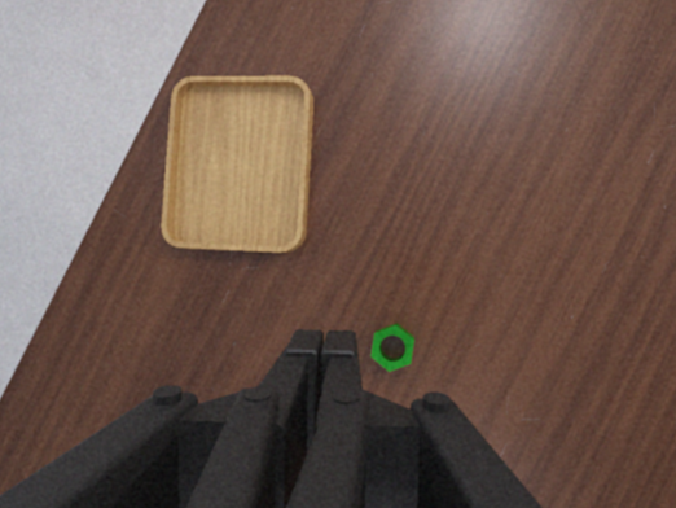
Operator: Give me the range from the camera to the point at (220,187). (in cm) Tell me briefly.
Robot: The depth is 41 cm.
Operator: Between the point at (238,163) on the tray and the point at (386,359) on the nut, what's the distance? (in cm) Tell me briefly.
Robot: 21 cm or so.
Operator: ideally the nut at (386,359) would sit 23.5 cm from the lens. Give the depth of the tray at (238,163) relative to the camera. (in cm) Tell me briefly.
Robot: Somewhere near 40.7 cm.
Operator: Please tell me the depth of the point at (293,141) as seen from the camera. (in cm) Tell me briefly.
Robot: Its depth is about 39.9 cm.
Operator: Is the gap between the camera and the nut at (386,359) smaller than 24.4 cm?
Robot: no
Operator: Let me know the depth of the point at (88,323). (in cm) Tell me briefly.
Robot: Roughly 43 cm from the viewpoint.
